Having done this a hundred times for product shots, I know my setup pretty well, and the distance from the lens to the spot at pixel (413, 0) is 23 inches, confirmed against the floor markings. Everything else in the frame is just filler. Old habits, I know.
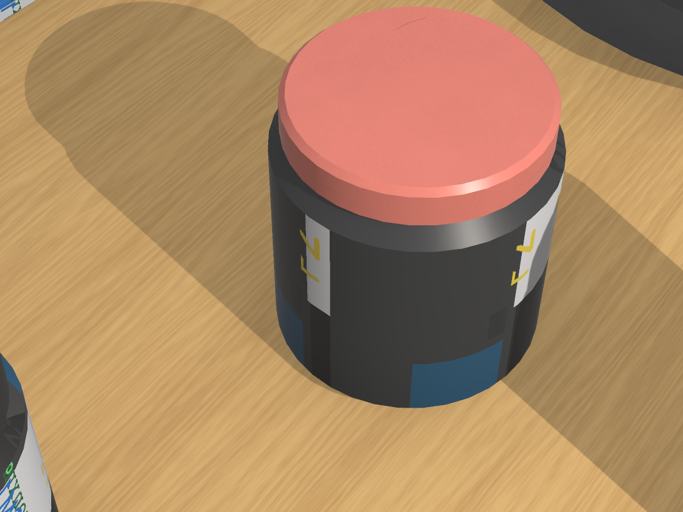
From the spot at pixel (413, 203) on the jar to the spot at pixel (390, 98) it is 1.5 inches.
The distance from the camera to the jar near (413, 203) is 14.5 inches.
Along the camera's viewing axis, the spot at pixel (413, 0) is 23 inches out.
